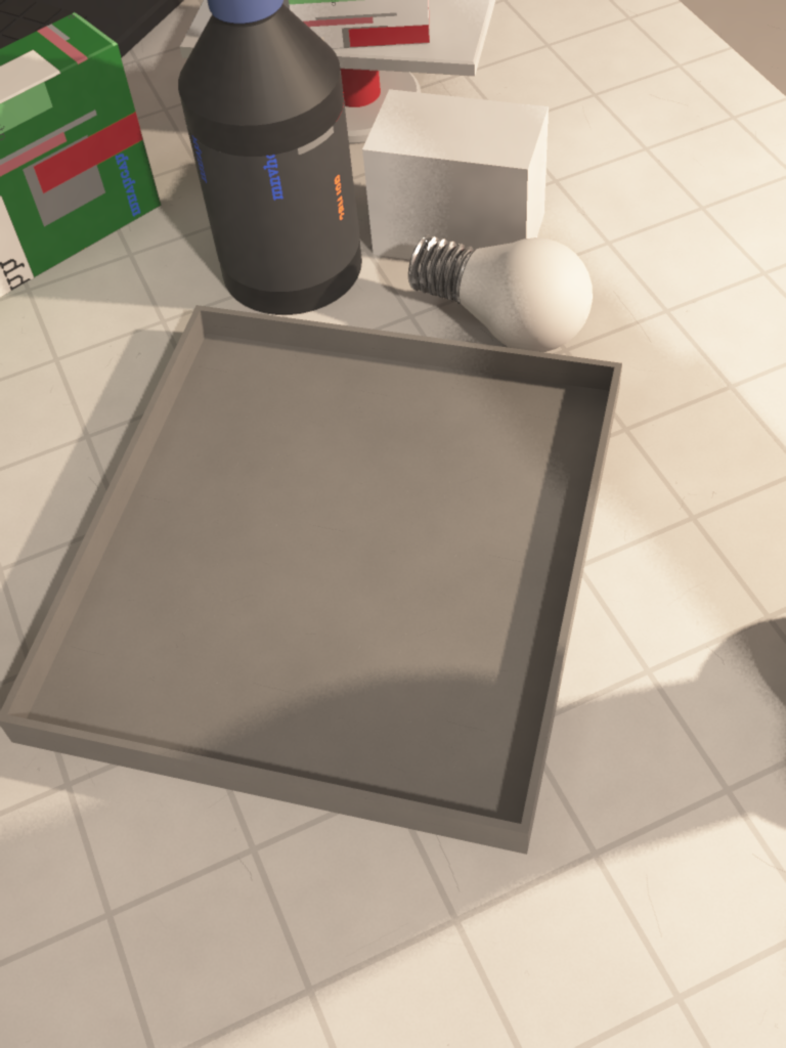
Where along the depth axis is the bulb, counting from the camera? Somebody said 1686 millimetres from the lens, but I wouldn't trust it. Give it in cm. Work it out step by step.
True span ≈ 8.0 cm
Opposite edges: (417, 291), (592, 296)
Span in pixels = √((592 − 417)² + (296 − 291)²) = 175 px
Focal length ≈ 1240 px
Depth = focal length × true span / span in pixels = 1240 × 8.0 / 175 = 56.7 cm
